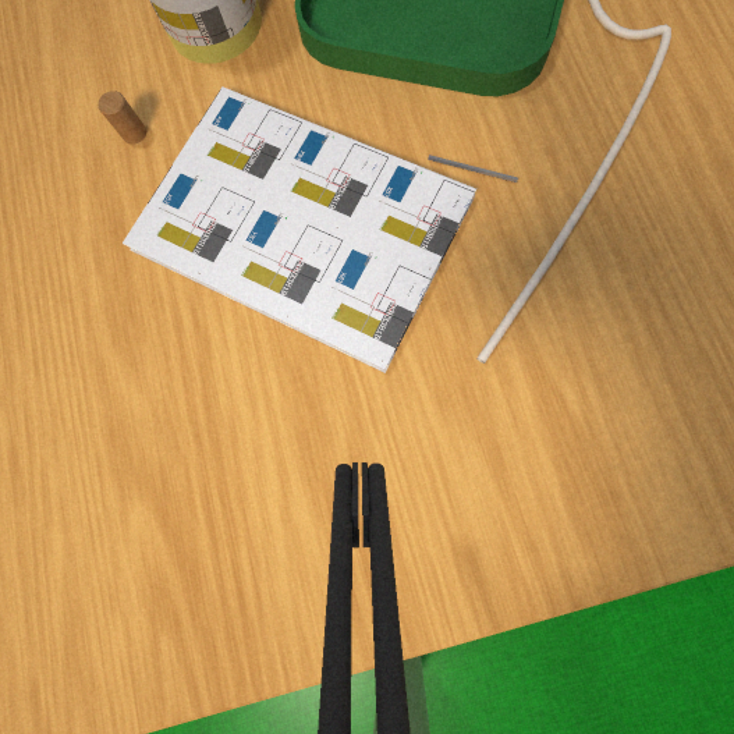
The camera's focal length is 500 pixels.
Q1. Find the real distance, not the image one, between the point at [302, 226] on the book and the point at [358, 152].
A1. About 6.1 centimetres

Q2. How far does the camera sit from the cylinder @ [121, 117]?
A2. About 32.1 centimetres

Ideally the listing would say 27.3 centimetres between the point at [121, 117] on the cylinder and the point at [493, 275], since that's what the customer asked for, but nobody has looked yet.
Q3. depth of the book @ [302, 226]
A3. About 31.1 centimetres

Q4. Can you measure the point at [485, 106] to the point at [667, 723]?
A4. About 128.9 centimetres

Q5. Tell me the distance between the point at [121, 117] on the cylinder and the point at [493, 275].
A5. About 25.9 centimetres

